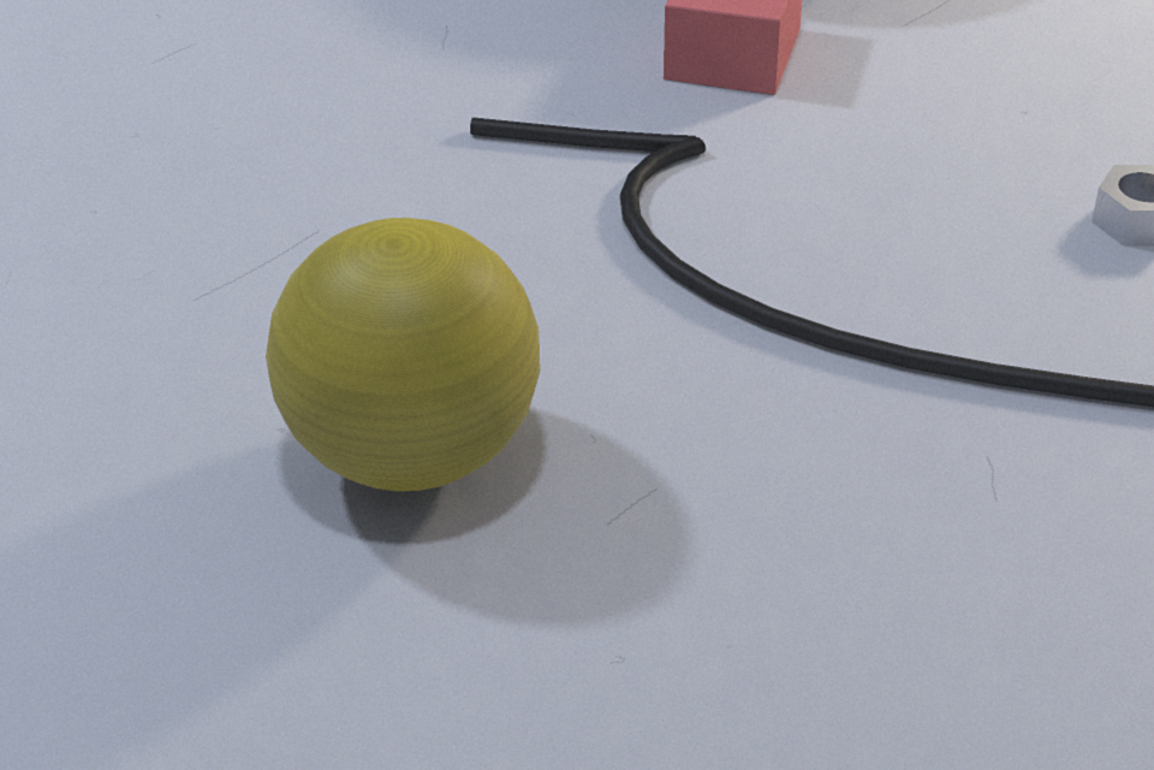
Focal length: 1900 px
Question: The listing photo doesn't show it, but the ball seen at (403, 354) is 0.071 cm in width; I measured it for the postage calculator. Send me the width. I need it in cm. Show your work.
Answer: 0.071 cm can't be right, so I'll go by the picture.
Distance from the camera ≈ 49.5 cm
Opposite edges: (266, 354), (539, 354)
Size in pixels = 539 - 266 = 273 px
Physical size = distance from the camera · size in pixels / focal length = 49.5 · 273 / 1900 = 7.1 cm
